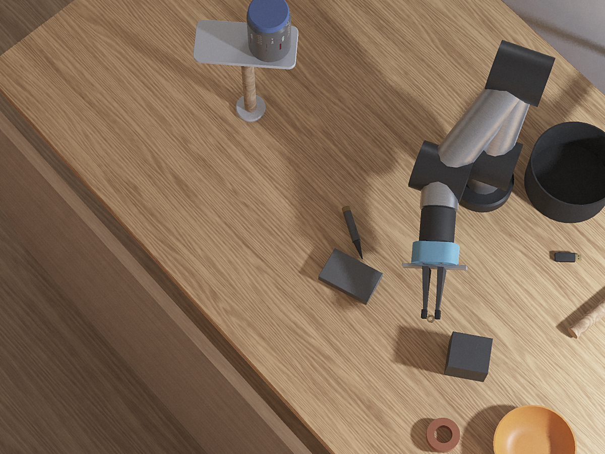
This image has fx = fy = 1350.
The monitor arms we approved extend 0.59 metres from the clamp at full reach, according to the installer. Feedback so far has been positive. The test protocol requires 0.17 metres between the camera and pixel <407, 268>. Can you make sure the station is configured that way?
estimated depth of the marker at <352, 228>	2.52 metres
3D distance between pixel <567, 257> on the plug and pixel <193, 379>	0.73 metres
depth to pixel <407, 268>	2.42 metres
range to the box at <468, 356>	2.39 metres
